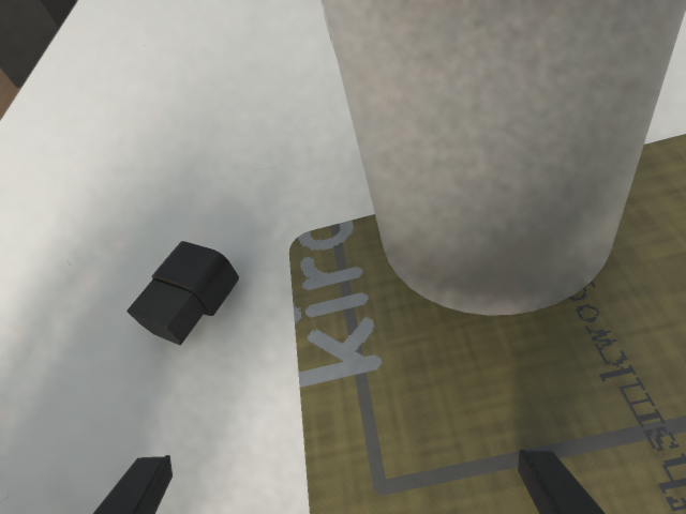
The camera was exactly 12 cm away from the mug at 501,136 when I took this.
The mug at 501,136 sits 12 cm from the camera.
